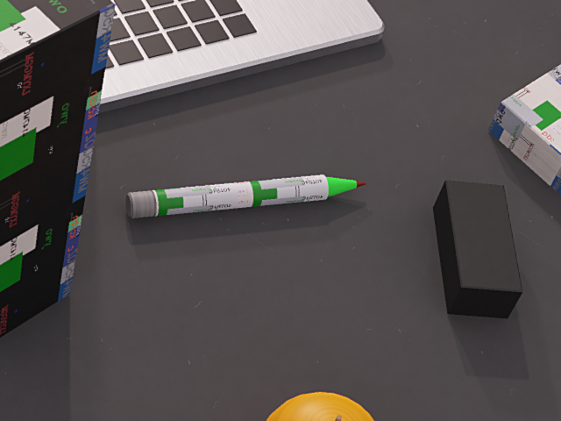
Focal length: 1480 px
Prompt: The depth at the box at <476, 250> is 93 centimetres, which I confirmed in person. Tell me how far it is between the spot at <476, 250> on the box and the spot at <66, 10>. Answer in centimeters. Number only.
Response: 34.9

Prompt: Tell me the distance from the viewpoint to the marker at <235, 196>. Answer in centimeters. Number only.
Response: 94

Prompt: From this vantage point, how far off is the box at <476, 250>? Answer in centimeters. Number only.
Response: 93

